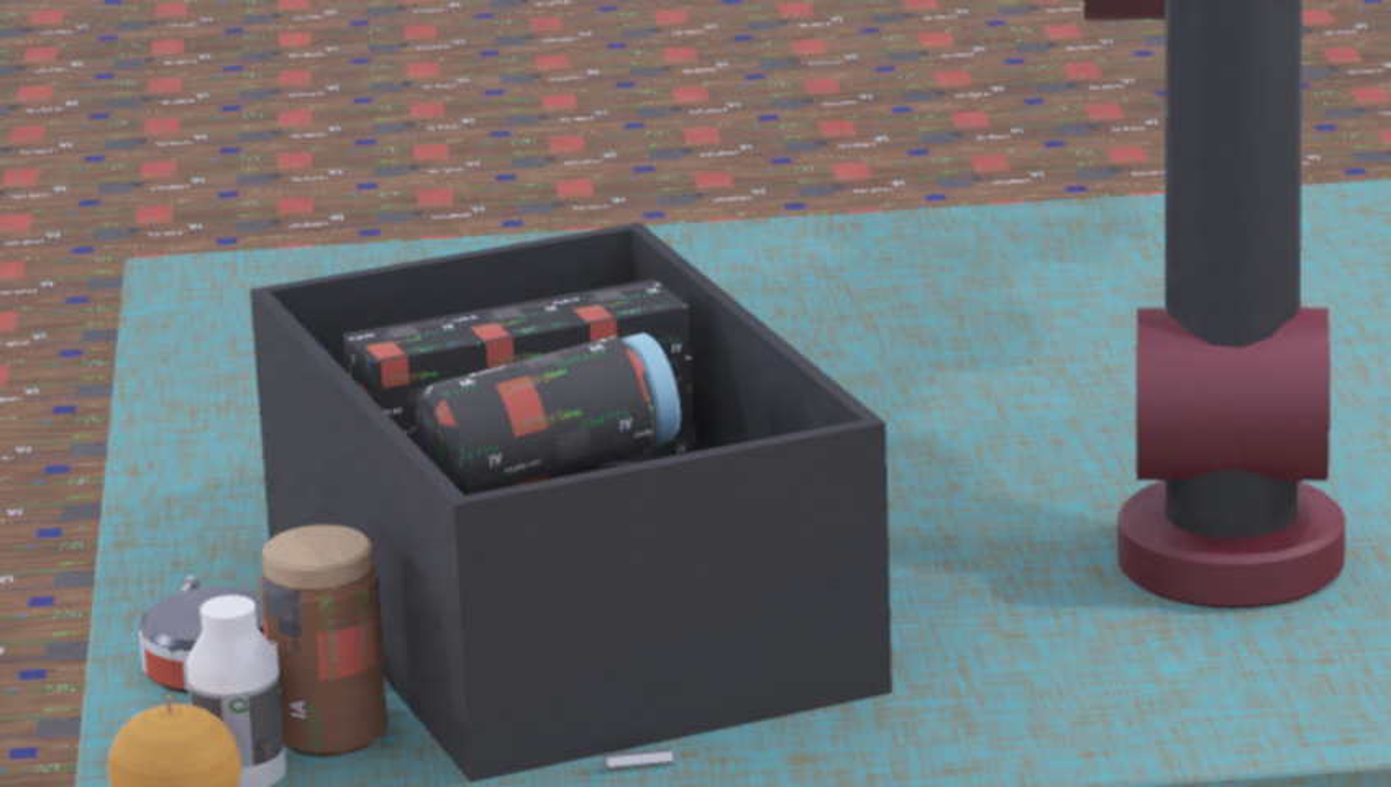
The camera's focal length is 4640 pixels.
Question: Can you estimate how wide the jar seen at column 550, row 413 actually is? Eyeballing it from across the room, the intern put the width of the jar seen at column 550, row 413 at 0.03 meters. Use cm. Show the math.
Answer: Distance from the camera: about 269.2 cm
Endpoints: (533, 359), (563, 475)
Size in pixels = sqrt((563 - 533)^2 + (475 - 359)^2) = 120 px
Actual size = distance from the camera * size in pixels / focal length = 269.2 * 120 / 4640 = 7.0 cm
